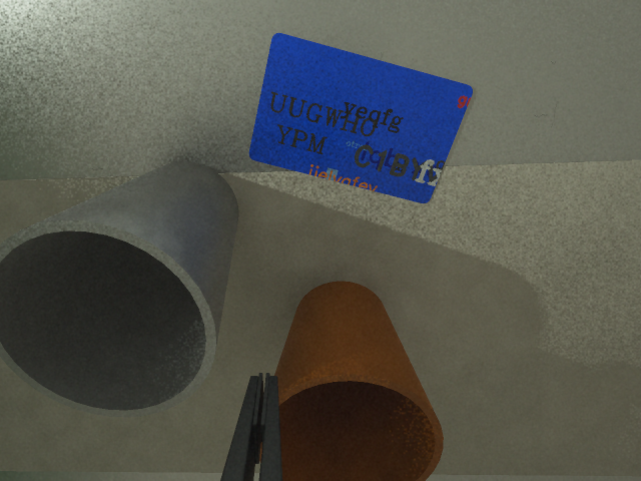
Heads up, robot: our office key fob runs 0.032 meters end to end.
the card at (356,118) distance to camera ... 0.191 meters.
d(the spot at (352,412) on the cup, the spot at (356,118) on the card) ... 0.137 meters.
